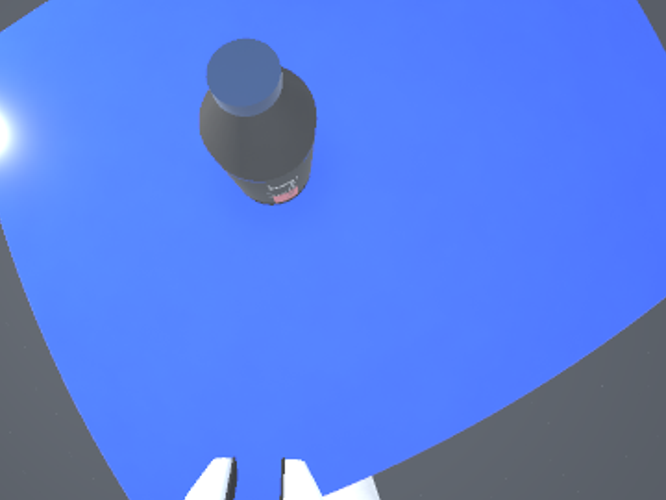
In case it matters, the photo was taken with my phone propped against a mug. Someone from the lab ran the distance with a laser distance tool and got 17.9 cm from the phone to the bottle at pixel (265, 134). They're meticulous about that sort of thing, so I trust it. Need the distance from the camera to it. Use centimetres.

17.9 cm

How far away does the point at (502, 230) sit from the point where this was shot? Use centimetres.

33.8 cm

